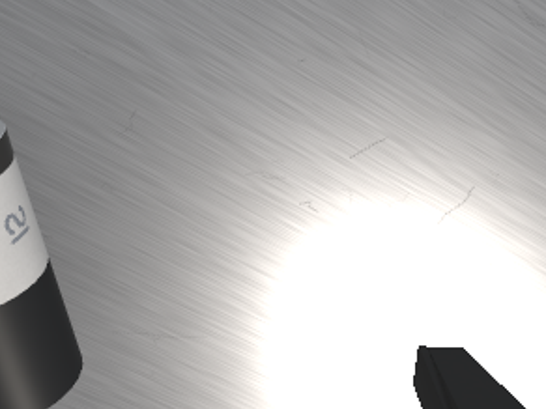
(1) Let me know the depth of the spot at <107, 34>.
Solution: 18.6 cm
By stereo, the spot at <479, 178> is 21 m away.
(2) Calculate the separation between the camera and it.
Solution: That 21 m doesn't fit this picture. I'd estimate 21.4 cm.
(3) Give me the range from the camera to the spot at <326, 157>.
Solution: 20.6 cm
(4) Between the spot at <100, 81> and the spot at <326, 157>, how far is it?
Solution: 5.5 cm
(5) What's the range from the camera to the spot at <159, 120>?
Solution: 19.6 cm
